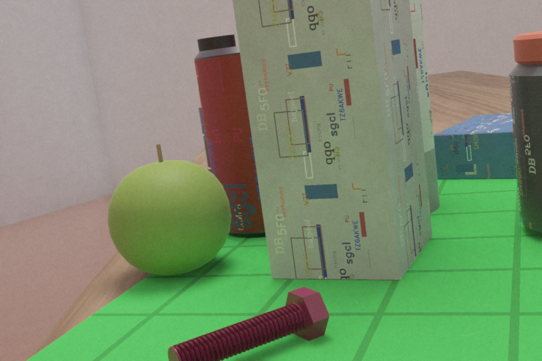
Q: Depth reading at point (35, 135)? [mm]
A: 4165
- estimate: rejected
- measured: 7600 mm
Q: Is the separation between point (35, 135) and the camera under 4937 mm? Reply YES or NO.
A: NO.
